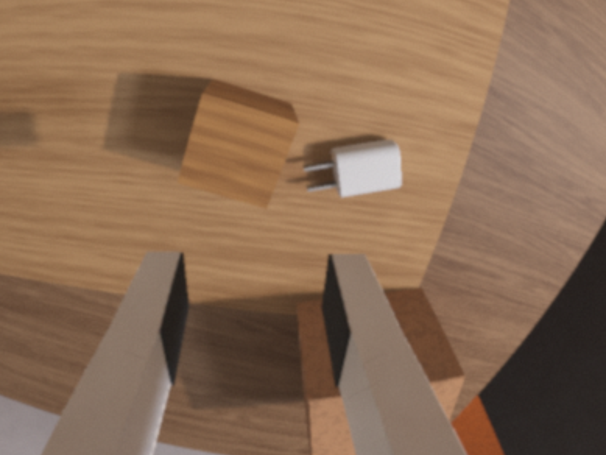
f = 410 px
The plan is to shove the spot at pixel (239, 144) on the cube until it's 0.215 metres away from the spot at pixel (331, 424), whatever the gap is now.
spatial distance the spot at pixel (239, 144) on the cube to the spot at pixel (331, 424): 0.165 metres
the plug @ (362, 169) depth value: 0.222 metres
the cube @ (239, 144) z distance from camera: 0.18 metres
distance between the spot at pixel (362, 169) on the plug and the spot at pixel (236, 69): 0.086 metres
